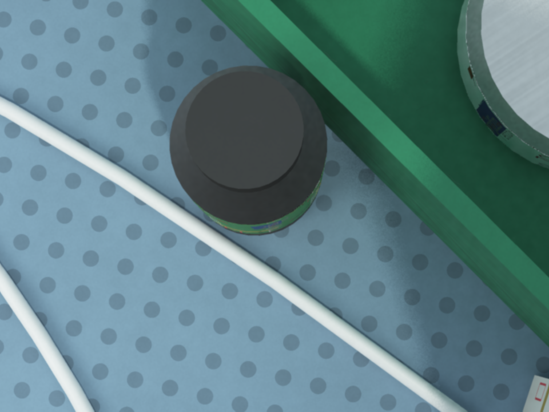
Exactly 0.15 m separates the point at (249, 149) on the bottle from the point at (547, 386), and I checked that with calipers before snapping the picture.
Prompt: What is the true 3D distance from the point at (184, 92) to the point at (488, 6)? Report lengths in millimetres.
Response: 116 millimetres

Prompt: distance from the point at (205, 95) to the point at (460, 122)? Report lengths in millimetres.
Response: 147 millimetres

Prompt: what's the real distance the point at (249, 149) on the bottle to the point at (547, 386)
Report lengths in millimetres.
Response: 150 millimetres

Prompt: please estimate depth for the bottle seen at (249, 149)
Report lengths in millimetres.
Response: 439 millimetres

